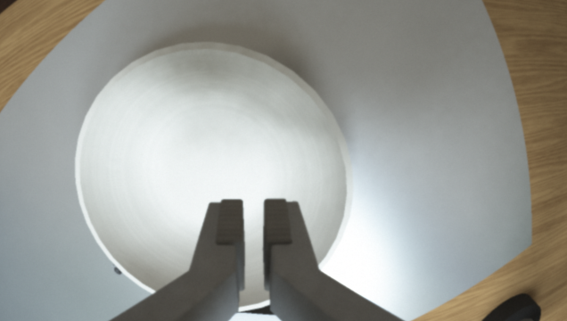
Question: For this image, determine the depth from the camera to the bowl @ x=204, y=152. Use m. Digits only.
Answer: 0.151

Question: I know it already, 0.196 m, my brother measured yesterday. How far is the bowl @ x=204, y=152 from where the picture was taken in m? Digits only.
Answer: 0.196

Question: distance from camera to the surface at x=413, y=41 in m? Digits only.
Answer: 0.185

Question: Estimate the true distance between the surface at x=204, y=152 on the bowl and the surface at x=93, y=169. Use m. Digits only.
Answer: 0.079

